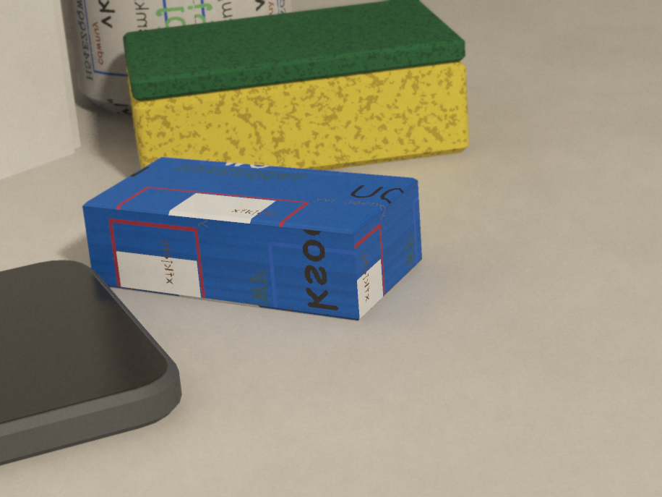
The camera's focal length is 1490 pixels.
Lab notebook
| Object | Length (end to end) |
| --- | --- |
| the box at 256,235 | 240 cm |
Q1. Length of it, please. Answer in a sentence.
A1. I think there's been a mix-up: it looks like 7.7 cm, not 240 cm.

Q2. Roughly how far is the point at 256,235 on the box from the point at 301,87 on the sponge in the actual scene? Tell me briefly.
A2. roughly 8.9 cm

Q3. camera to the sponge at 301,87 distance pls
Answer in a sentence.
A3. It's 39.5 cm away.

